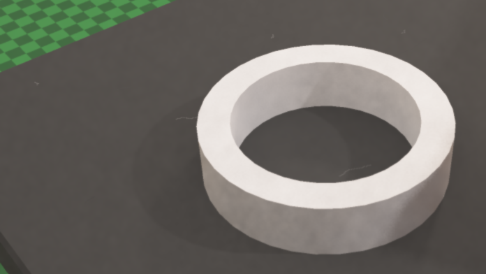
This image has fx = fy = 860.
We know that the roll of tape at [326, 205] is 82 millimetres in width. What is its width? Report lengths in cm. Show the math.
Actual span ≈ 8.2 cm (from the question)
Answer: 8.2 cm
